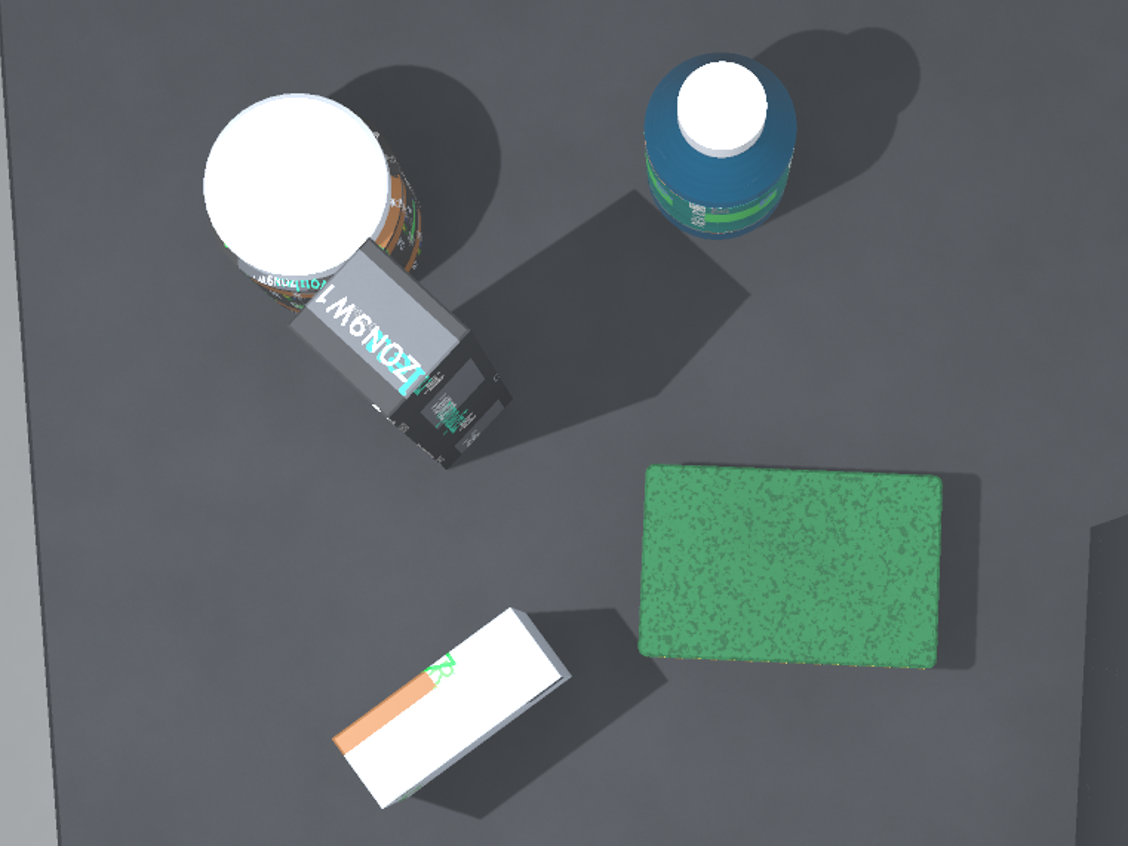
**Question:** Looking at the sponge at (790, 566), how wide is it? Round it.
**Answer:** 7 cm, roughly.

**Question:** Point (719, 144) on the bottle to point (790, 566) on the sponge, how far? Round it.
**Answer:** It's about 16 cm.

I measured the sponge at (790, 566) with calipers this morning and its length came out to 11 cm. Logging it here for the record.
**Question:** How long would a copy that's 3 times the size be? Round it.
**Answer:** It works out to 33 cm.

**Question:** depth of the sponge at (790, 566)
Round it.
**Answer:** 94 cm.

